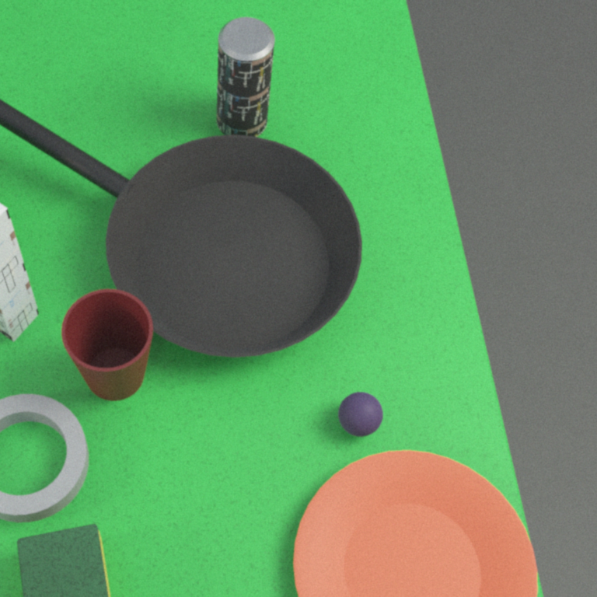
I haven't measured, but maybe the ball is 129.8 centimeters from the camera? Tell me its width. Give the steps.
Distance from the camera ~ 94.1 cm
Opposite edges: (338, 414), (382, 414)
Size in the image = 382 - 338 = 44 px
Focal length ~ 1080 px
Real size = distance from the camera * size in the image / focal length = 94.1 * 44 / 1080 = 3.8 cm
